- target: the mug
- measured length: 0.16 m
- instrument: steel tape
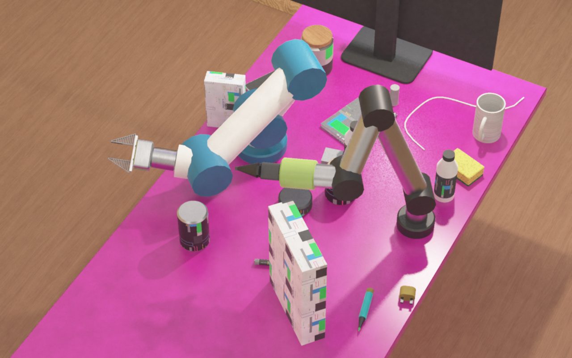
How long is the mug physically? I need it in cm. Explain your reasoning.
Physical size ≈ 16.0 cm (given)
No estimate is needed, so the answer is 16.0 cm.
